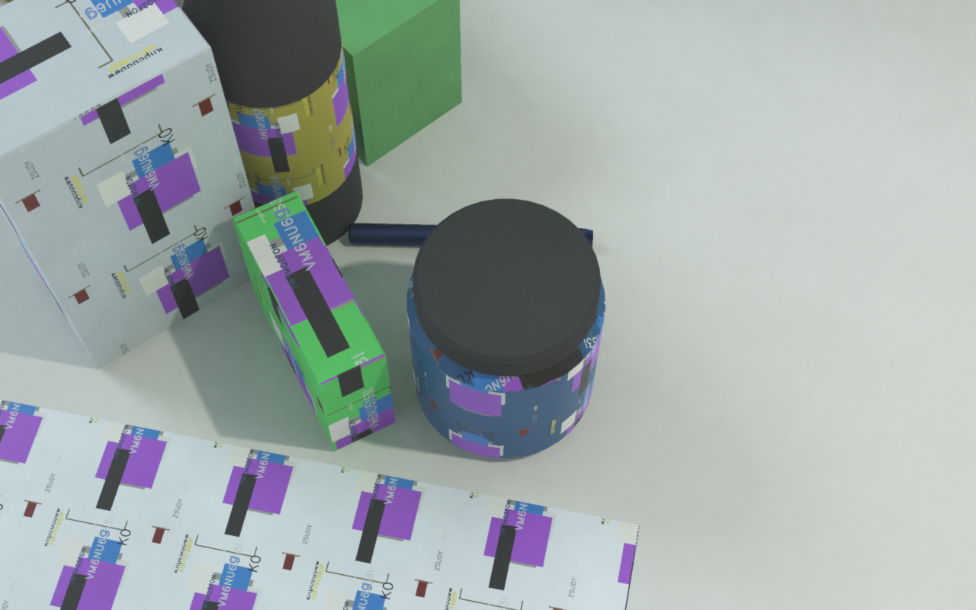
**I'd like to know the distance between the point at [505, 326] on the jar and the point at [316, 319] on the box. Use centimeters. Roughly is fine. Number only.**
8

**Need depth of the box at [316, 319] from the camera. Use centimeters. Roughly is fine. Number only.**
56

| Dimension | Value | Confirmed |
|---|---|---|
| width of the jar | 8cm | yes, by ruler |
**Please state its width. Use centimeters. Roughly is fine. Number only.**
8

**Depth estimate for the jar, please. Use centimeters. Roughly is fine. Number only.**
57

